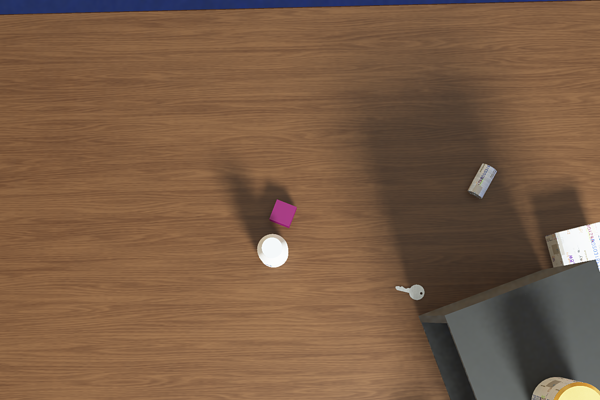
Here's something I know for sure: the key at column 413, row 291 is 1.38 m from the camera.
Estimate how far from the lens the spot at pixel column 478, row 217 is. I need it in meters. 1.39
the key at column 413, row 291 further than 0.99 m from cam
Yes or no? Yes
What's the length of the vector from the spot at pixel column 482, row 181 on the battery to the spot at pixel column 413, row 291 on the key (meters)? 0.16
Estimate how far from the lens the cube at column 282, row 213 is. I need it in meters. 1.37
